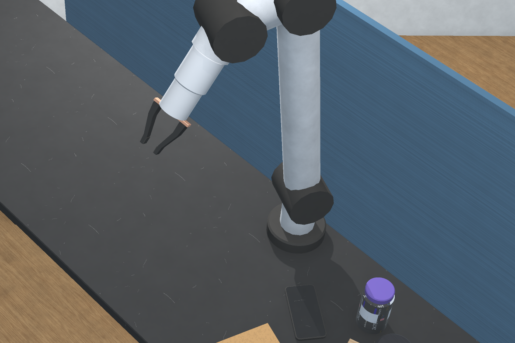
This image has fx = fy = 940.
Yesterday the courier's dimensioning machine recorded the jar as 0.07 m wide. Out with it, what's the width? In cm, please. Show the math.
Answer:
Real size ≈ 7.0 cm (your figure)
So the width is 7.0 cm.
